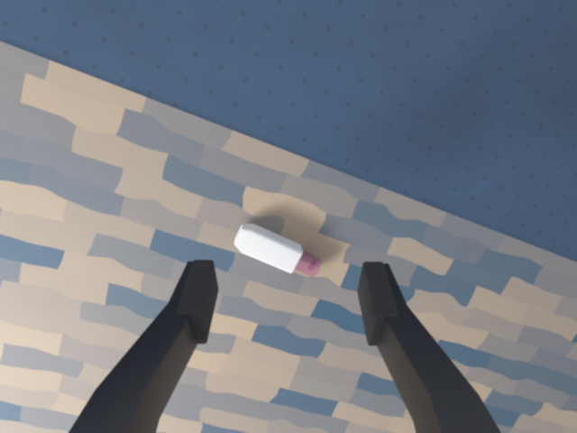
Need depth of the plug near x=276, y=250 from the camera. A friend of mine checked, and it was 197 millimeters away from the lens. 197 millimeters.
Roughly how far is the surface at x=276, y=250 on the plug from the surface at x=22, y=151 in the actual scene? About 151 millimeters.
